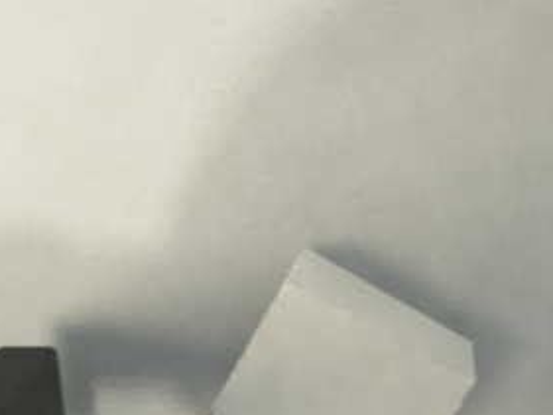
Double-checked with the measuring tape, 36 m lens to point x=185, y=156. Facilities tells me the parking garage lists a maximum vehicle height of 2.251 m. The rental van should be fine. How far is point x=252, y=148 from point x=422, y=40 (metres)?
0.033 m.
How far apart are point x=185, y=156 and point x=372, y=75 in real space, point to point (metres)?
0.034 m.
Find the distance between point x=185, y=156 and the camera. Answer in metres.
About 0.149 m, going by the photo. Is 36 m a typo?
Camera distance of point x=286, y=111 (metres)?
0.144 m.
